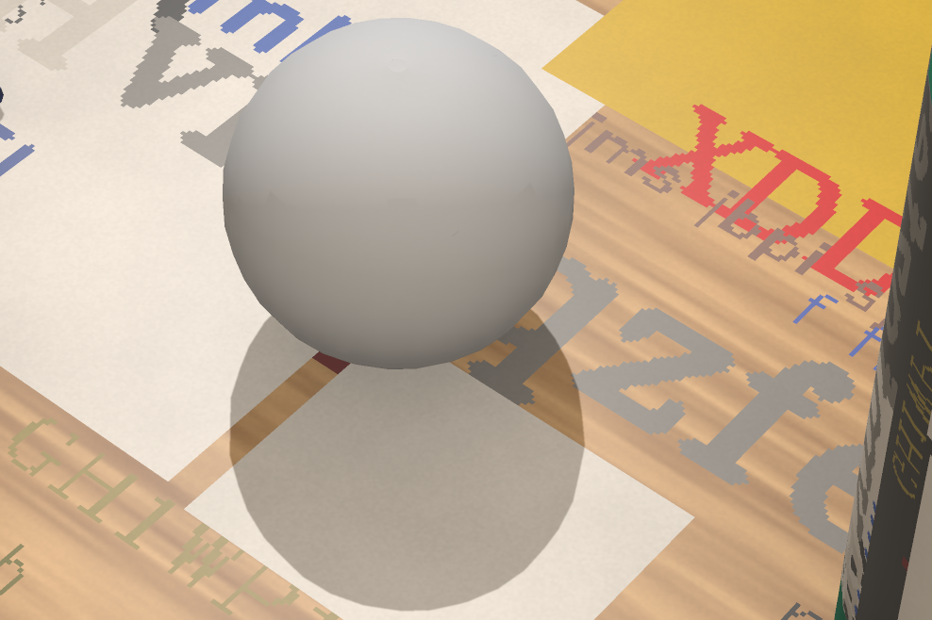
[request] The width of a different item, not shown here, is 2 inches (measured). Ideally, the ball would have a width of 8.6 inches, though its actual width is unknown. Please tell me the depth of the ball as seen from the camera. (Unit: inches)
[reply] about 16.2 inches
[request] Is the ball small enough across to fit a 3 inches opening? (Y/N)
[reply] Y
